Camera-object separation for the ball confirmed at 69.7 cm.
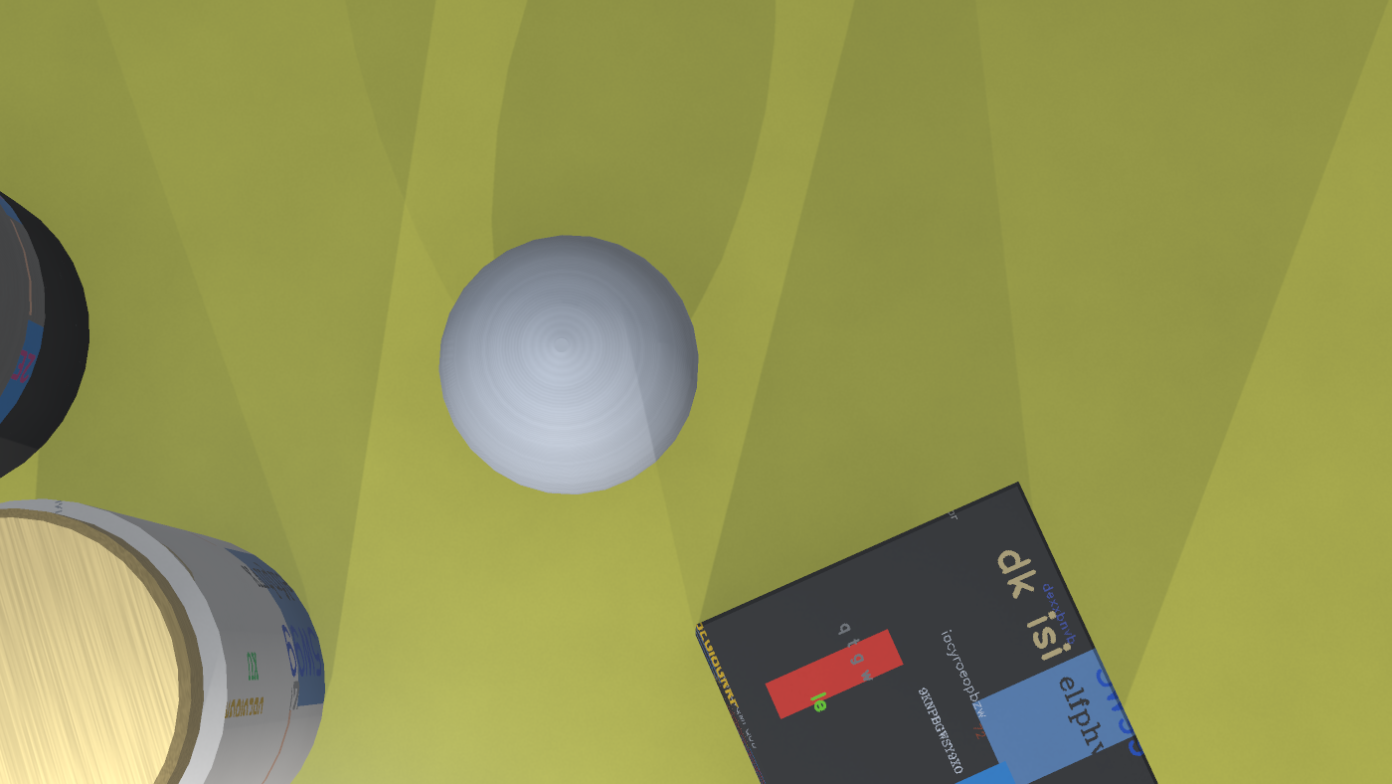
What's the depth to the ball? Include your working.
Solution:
Distance = 69.7 cm (as stated)
There's nothing to calculate: the depth is 69.7 cm.
